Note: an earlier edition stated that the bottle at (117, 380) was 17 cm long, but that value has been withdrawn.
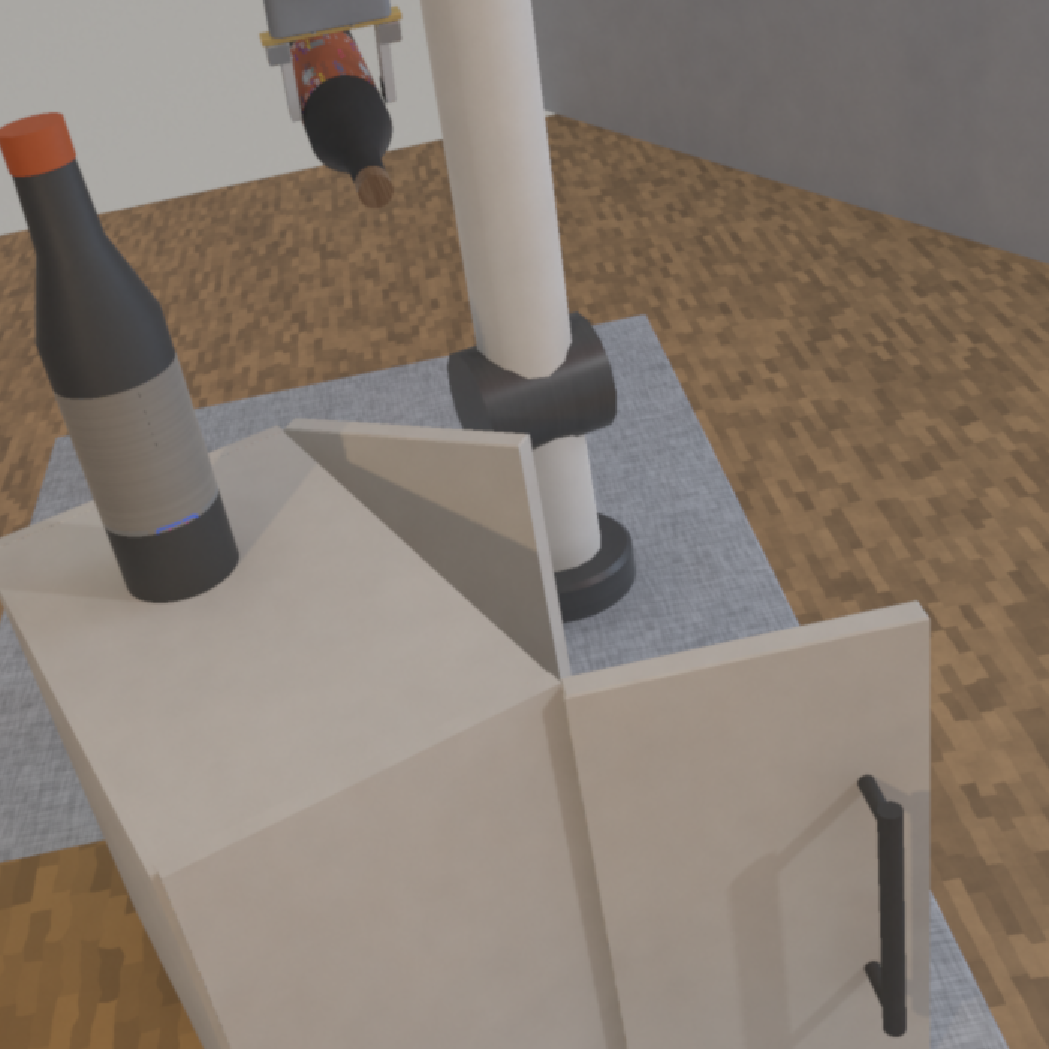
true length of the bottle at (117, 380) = 23.4 cm
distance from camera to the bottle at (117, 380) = 66.3 cm
